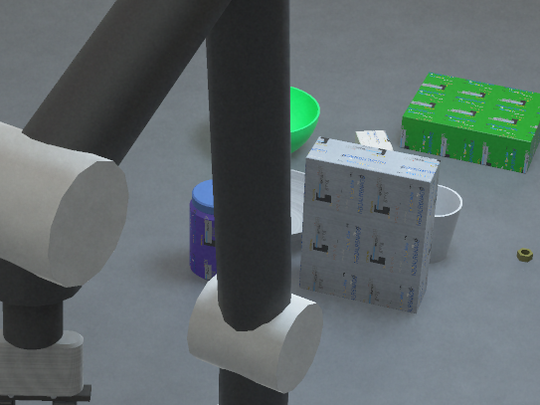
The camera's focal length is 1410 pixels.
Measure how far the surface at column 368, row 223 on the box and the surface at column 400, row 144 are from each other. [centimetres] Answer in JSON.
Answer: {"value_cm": 43.4}
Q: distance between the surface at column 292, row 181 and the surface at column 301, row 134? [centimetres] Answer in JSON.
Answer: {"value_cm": 9.2}
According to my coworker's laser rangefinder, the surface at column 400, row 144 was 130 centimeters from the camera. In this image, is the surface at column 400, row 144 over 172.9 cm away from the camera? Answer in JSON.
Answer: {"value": false}
